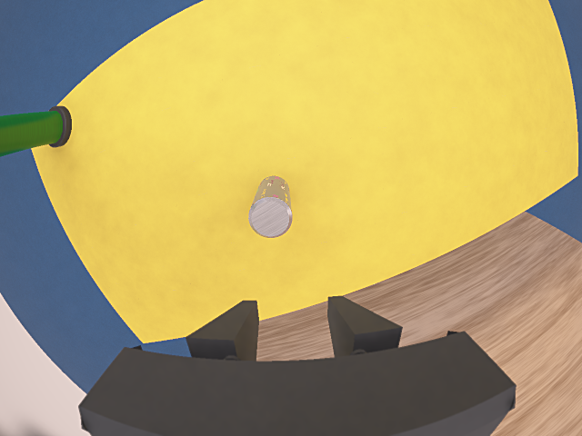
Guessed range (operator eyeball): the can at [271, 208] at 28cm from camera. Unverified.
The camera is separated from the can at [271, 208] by 29cm.
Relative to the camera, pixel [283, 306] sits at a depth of 51cm.
